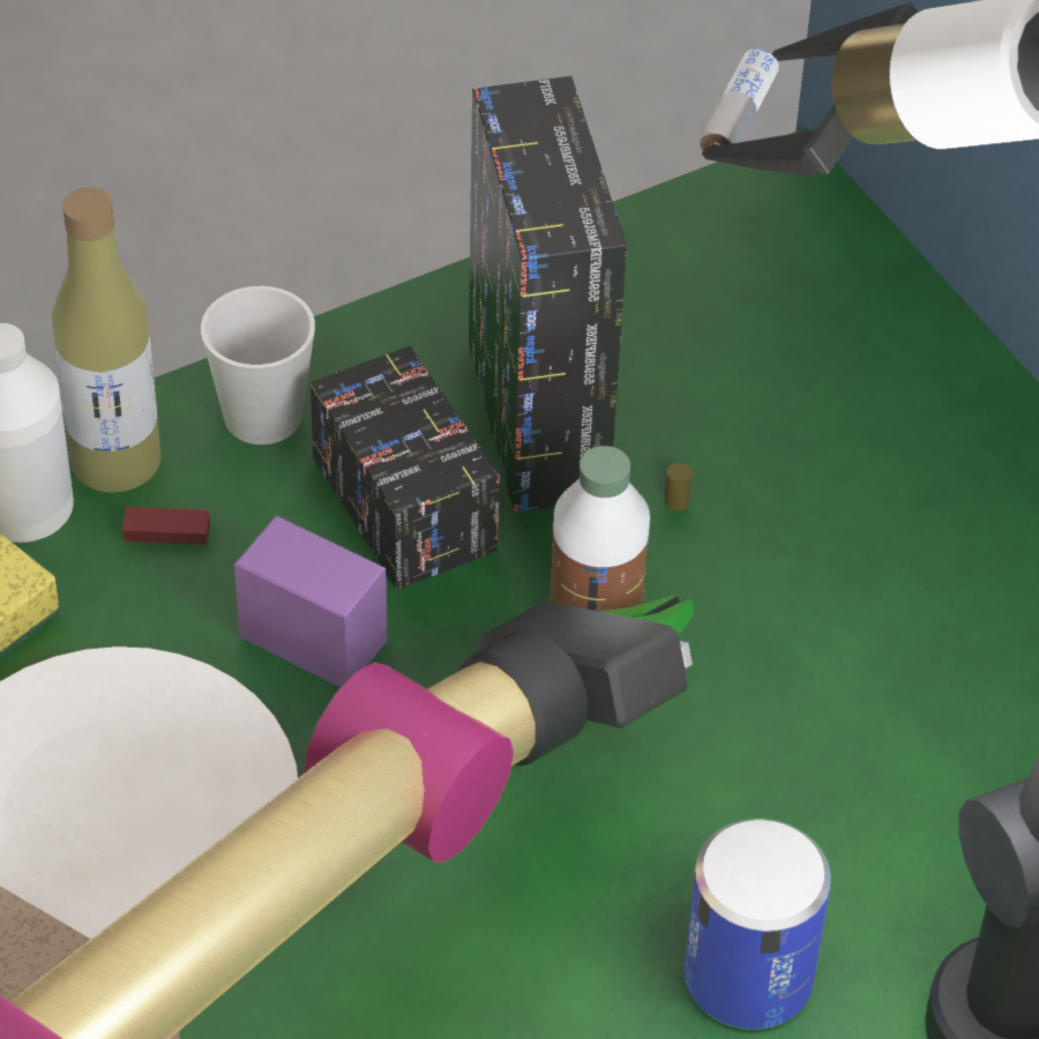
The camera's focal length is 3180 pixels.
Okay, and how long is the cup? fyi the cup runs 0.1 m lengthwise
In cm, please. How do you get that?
Actual span ≈ 10.0 cm (from the question)
There's nothing to calculate: the length is 10.0 cm.
